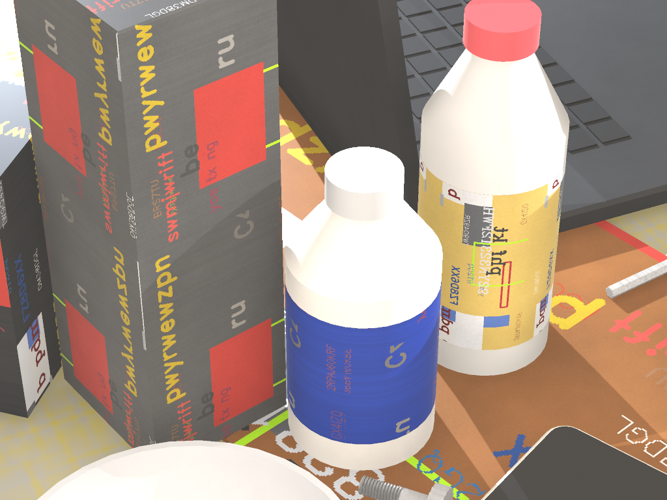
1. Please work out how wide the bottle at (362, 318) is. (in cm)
6.1 cm
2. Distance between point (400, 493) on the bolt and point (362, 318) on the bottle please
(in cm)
7.5 cm
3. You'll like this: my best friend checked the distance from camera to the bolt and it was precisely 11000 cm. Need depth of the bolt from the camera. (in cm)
It looks closer to 66.5 cm, so I'd double-check that 11000 cm.
